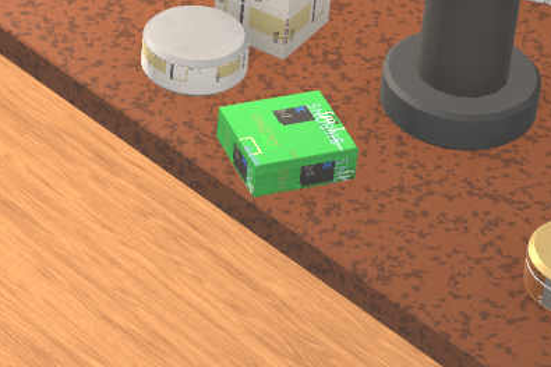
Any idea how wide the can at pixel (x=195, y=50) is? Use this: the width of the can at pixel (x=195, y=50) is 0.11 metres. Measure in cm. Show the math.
Actual size = 11.0 cm, as given
No estimate is needed, so the answer is 11.0 cm.
